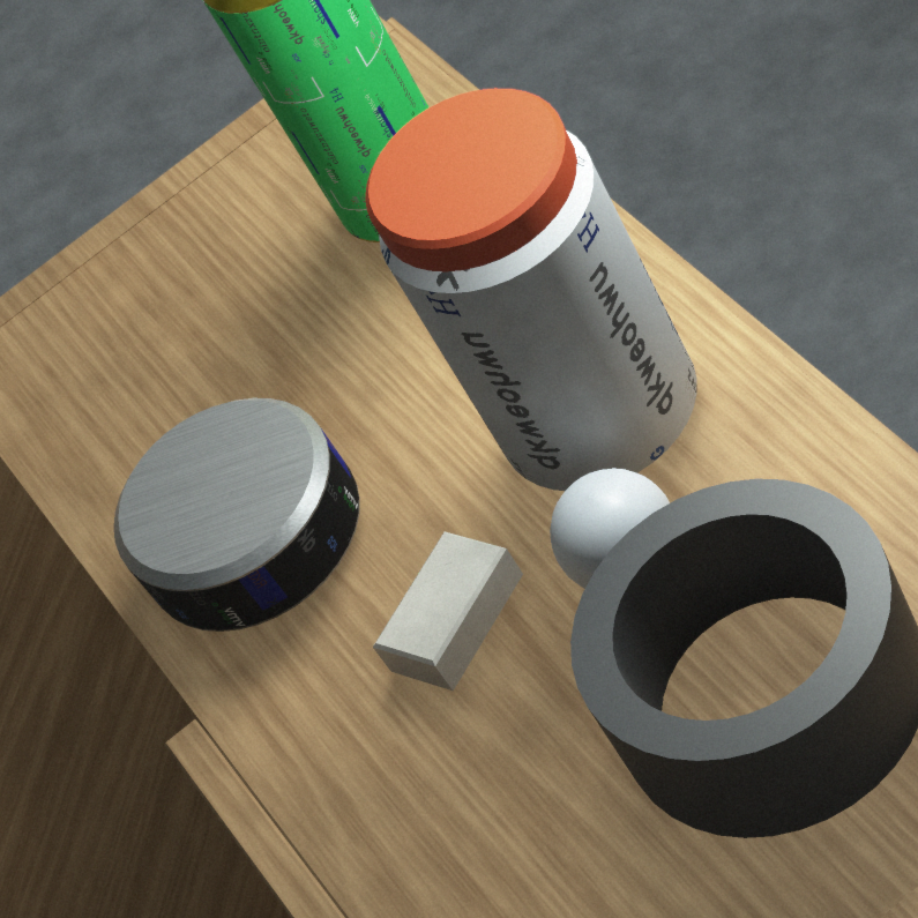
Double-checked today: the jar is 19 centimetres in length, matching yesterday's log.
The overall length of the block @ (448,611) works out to 7 centimetres.
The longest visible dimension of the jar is 19 centimetres.
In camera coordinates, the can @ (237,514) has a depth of 121 centimetres.
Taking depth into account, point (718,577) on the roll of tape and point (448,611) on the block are 13 centimetres apart.
